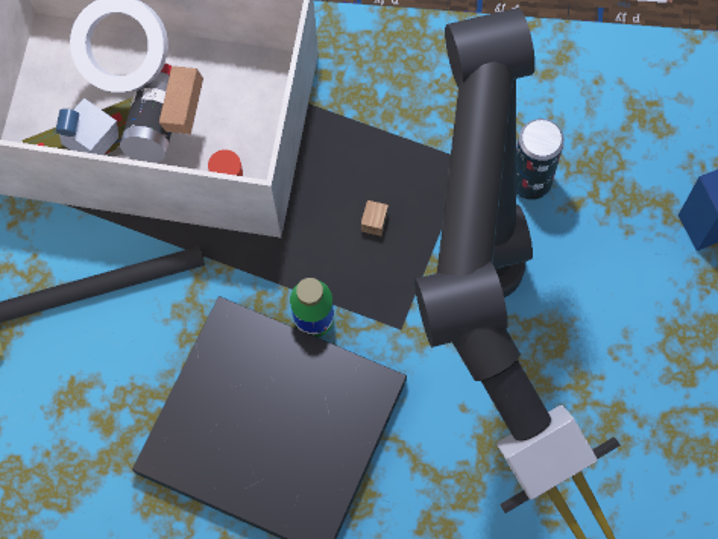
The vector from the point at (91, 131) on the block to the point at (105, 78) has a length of 7 centimeters.
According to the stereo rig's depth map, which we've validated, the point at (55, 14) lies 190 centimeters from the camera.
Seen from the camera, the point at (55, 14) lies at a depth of 190 centimeters.
